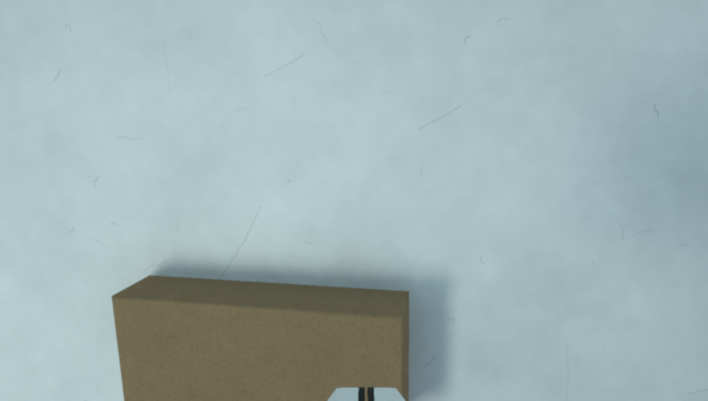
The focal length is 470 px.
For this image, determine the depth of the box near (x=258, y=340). Approx. 0.249m.
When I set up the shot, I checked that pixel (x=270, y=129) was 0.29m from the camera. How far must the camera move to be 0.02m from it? 0.27m.
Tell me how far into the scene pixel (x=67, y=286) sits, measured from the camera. Approx. 0.345m.
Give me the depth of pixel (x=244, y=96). Approx. 0.289m.
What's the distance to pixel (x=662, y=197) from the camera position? Approx. 0.252m.
